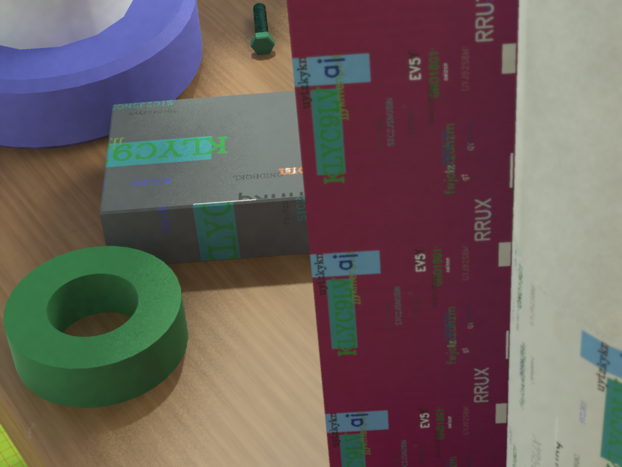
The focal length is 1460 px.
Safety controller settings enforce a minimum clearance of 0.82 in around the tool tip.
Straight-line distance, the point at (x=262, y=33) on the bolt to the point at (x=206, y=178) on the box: 5 in.
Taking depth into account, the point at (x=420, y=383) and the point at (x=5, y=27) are 10.9 in apart.
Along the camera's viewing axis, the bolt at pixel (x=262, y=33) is 25.5 in out.
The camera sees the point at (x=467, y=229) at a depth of 14.7 in.
